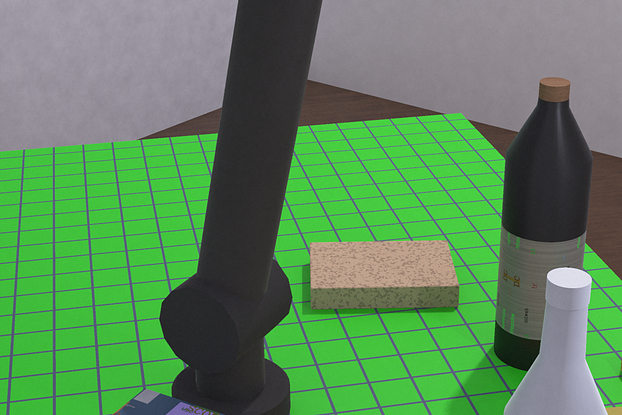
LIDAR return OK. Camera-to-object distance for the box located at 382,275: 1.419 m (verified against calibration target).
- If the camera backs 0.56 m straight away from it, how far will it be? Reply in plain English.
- It works out to 1.979 m.
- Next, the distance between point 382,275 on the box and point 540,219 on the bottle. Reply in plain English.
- Straight line: 0.279 m.
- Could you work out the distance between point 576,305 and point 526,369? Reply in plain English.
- It comes to 0.483 m.
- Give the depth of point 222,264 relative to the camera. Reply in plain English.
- The depth is 1.09 m.
